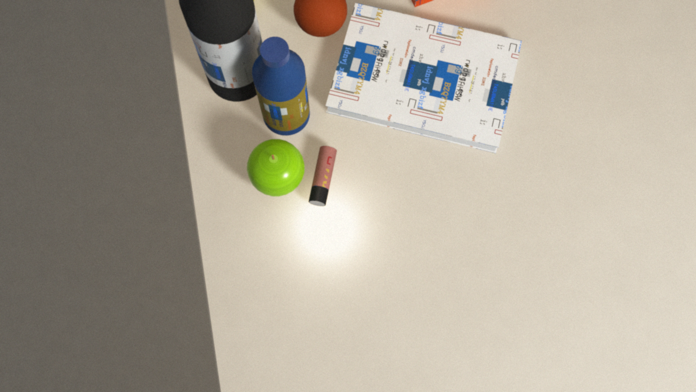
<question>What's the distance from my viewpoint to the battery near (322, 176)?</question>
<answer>0.979 m</answer>
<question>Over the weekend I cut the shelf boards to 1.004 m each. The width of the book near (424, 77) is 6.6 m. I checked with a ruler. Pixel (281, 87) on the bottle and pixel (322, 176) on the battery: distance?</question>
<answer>0.132 m</answer>
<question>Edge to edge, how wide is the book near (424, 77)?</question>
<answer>That 6.6 m doesn't fit this picture. I'd estimate 0.149 m.</answer>
